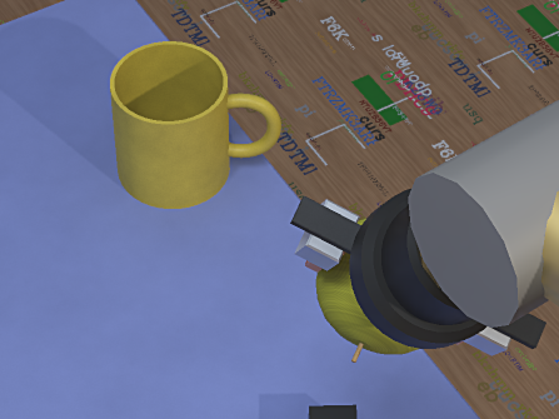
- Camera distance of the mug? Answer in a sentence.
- The camera is 4.2 feet from the mug.
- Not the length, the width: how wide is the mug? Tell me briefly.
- About 0.3 feet.
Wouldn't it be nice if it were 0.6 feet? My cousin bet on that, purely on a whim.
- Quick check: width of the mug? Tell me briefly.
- Around 0.3 feet across.
